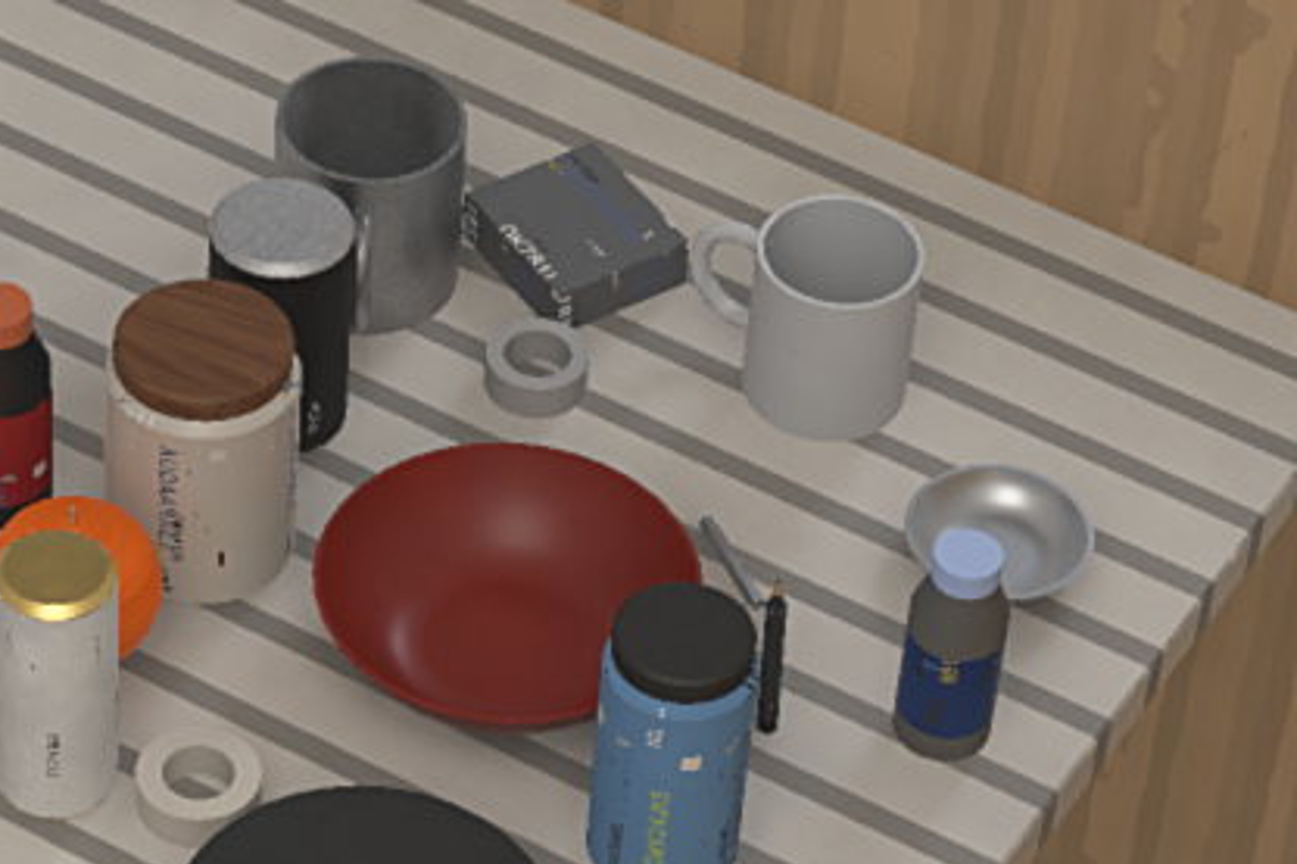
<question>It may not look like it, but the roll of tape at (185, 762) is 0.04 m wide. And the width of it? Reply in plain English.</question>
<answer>0.04 m, as you mentioned.</answer>
